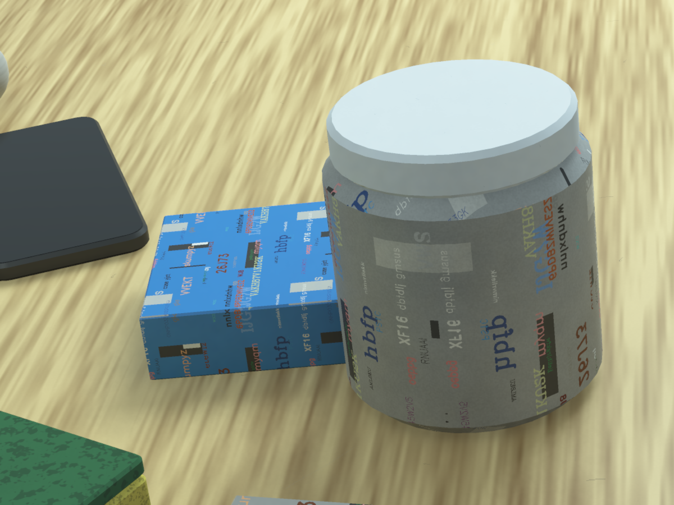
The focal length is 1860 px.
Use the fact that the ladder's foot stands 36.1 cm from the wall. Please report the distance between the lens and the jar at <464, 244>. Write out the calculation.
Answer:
Actual span ≈ 12.7 cm
Edge pixels: (445, 61), (486, 431)
Apparent span = sqrt((486 - 445)^2 + (431 - 61)^2) = 372 px
Depth = focal length * actual span / apparent span = 1860 * 12.7 / 372 = 63.5 cm
